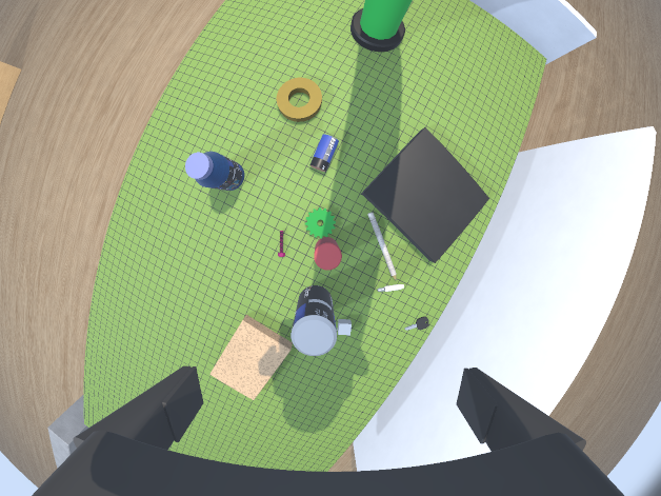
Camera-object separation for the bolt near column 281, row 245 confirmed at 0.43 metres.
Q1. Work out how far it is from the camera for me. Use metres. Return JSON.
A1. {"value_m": 0.43}

